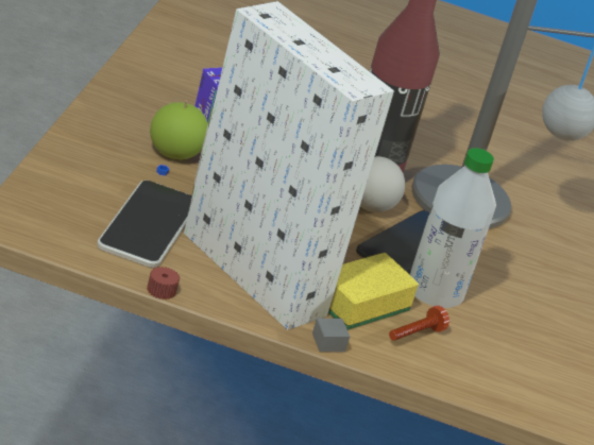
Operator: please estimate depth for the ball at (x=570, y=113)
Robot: approximately 1.98 m
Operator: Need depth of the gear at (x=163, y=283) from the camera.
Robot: approximately 1.82 m
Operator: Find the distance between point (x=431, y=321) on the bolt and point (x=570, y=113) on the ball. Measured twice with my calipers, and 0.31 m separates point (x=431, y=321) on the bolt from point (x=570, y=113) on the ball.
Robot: 0.31 m
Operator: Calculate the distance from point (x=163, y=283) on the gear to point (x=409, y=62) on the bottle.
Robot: approximately 0.41 m
